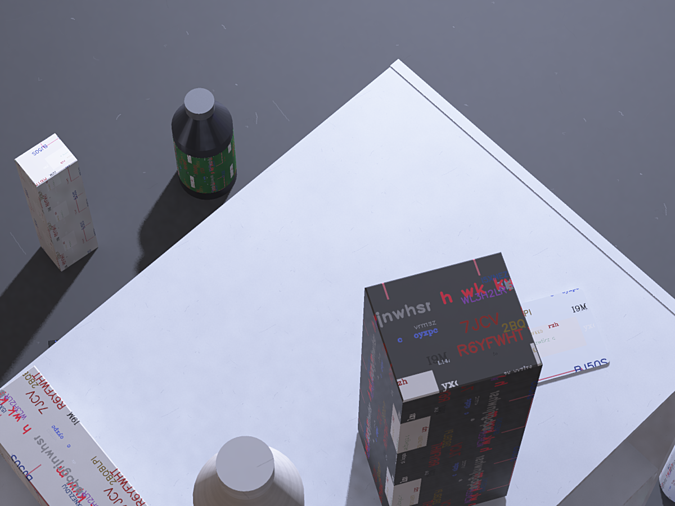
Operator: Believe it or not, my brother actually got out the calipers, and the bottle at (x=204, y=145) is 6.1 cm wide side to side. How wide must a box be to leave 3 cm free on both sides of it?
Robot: 12.1 cm
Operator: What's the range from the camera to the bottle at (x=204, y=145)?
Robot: 182.9 cm
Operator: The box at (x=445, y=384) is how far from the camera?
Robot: 90.4 cm
